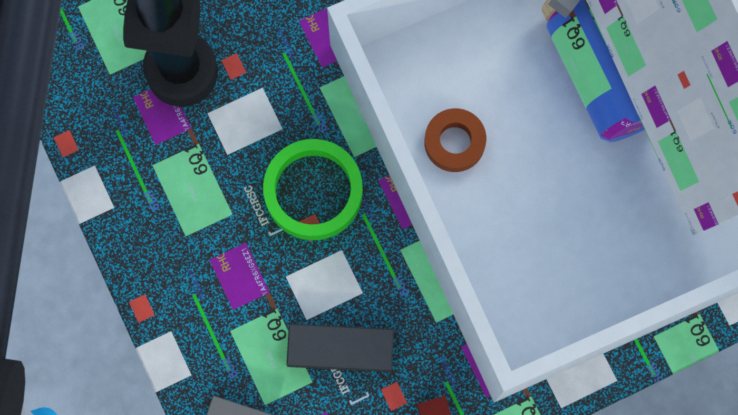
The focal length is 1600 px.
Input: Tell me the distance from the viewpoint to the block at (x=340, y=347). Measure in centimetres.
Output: 156
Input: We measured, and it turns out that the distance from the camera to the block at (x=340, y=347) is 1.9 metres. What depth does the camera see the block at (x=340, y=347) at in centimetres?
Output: 190
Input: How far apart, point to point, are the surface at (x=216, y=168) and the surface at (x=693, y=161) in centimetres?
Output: 58
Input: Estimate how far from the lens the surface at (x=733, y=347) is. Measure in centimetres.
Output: 274
